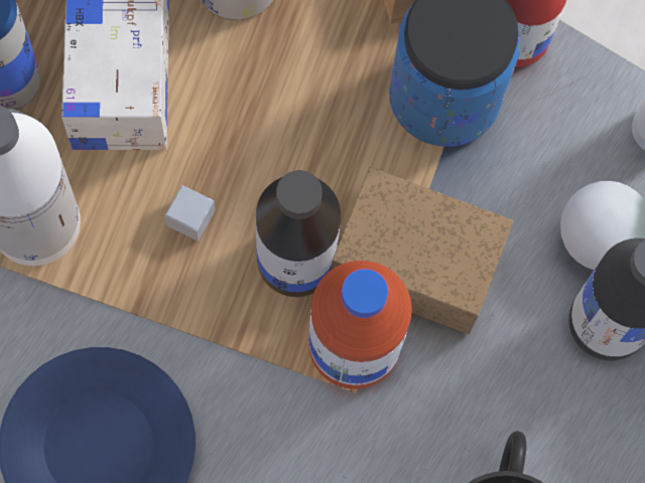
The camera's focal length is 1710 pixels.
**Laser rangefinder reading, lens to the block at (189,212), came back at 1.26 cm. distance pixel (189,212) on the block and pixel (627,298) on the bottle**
About 0.328 m.

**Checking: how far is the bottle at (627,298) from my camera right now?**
About 1.145 m.

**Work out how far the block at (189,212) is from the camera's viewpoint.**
About 1.26 m, going by the photo. Is 1.26 cm a typo?

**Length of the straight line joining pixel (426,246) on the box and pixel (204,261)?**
About 0.172 m.

